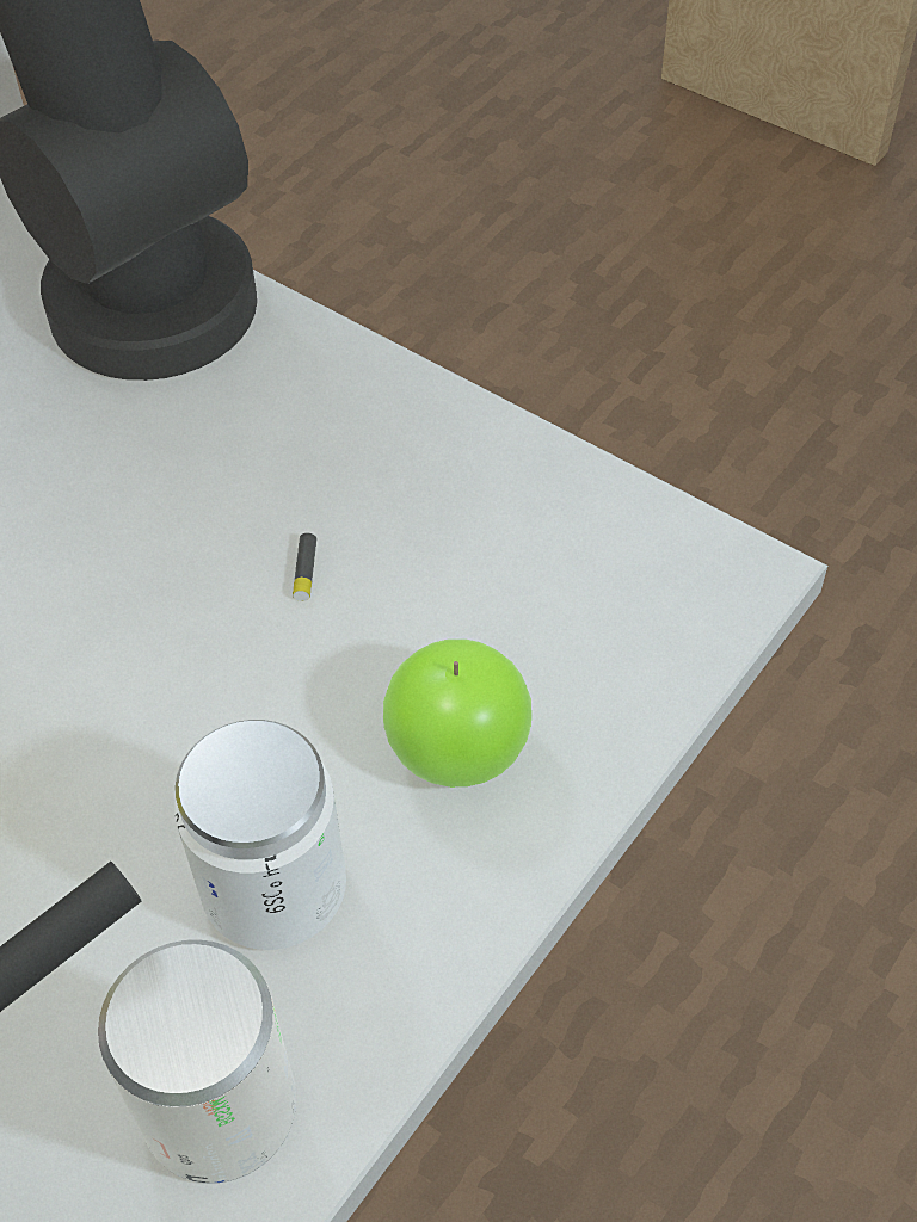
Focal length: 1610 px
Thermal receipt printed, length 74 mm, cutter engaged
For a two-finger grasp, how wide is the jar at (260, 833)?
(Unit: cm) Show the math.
Distance ≈ 75.7 cm
Edge pixels: (184, 846), (337, 822)
Span in pixels = sqrt((337 - 184)^2 + (846 - 822)^2) = 155 px
Actual span = distance * span in pixels / focal length = 75.7 * 155 / 1610 = 7.3 cm
